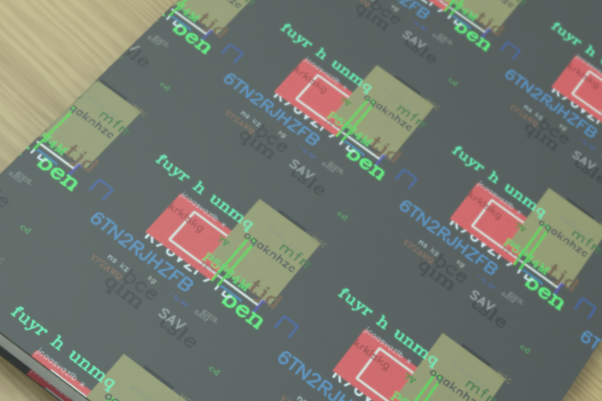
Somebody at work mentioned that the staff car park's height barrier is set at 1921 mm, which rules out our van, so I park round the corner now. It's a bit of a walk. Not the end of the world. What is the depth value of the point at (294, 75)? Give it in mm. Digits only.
502

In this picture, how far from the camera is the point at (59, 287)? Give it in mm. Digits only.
447

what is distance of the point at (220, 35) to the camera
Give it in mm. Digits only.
503

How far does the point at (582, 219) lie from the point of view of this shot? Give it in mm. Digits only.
502

